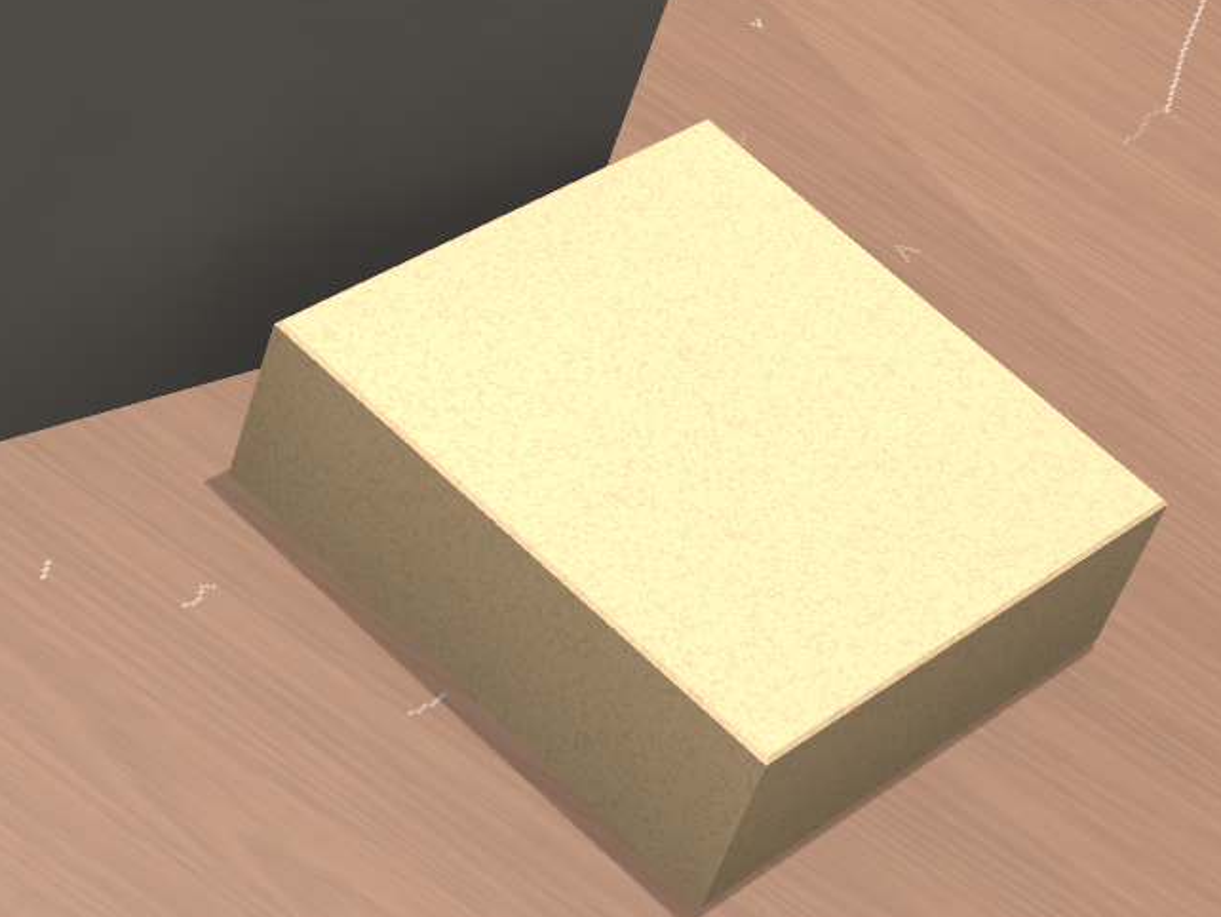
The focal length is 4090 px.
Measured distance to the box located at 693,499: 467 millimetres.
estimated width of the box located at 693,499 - 84 millimetres
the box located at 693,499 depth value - 467 millimetres
